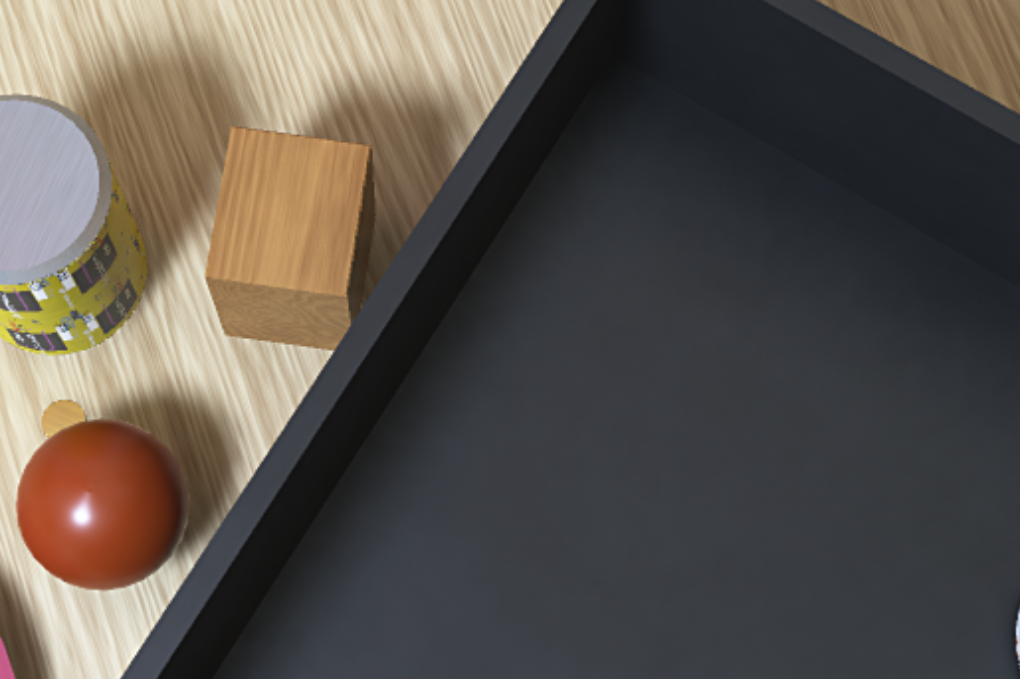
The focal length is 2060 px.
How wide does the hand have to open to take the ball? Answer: Just about 64 mm.
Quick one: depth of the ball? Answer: The camera is 771 mm from the ball.
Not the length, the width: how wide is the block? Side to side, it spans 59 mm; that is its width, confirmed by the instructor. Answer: It's 59 mm.
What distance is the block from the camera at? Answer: Depth: 779 mm.
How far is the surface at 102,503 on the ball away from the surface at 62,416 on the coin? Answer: 85 mm
